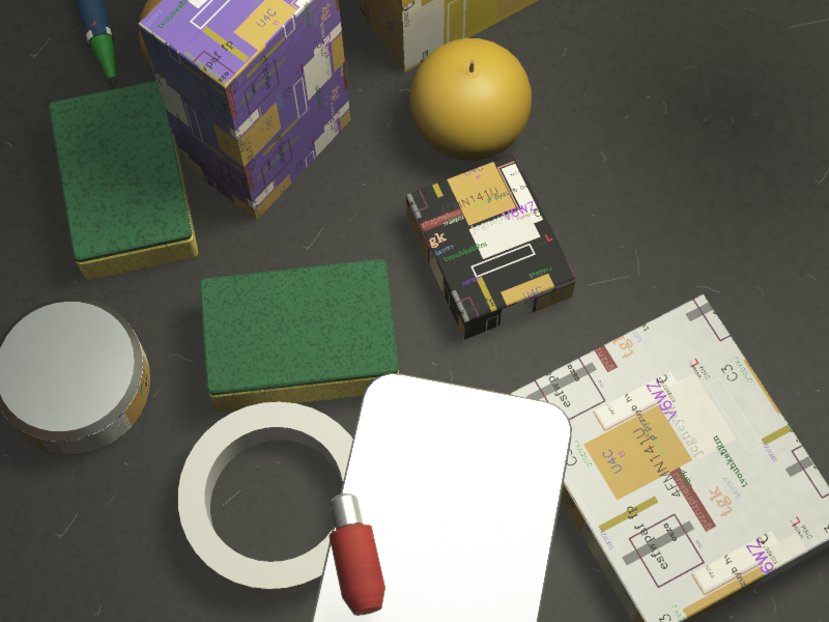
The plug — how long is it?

1.8 inches

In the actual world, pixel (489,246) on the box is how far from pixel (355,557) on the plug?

14.4 inches

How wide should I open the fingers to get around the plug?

0.6 inches

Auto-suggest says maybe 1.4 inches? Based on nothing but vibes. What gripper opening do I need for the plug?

0.6 inches

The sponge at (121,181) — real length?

4.4 inches

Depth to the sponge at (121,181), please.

37.6 inches

